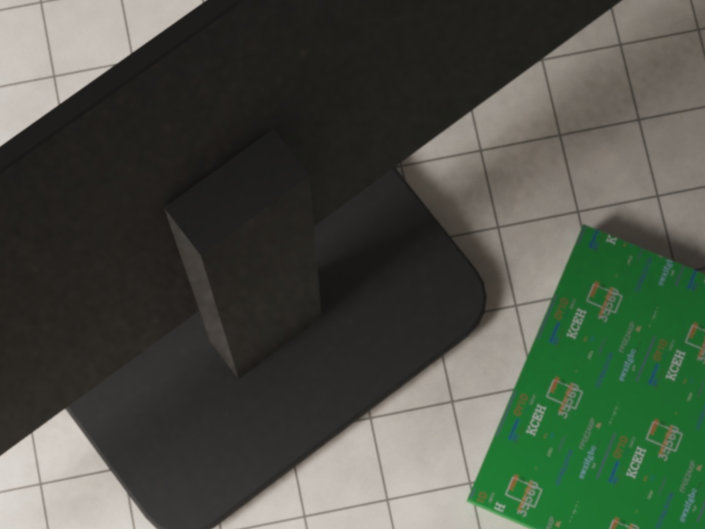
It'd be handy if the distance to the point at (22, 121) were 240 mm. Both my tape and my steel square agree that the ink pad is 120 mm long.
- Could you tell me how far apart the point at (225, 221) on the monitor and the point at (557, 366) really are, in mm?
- 312 mm.
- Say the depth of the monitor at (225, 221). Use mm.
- 831 mm.
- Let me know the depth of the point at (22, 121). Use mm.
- 1134 mm.
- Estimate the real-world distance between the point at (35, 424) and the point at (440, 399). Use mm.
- 223 mm.
